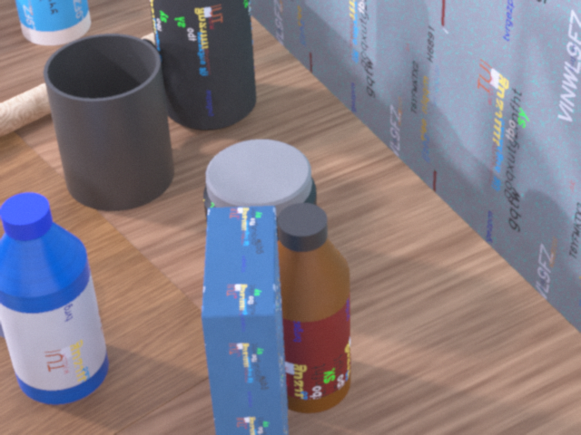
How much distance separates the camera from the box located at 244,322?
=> 649 millimeters
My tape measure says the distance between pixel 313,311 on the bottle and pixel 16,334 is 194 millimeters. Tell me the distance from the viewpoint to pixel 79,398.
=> 846 millimeters
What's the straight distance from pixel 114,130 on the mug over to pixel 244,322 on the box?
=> 329 millimeters
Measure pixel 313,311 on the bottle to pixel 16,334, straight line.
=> 194 millimeters
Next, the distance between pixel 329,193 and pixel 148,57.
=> 177 millimeters
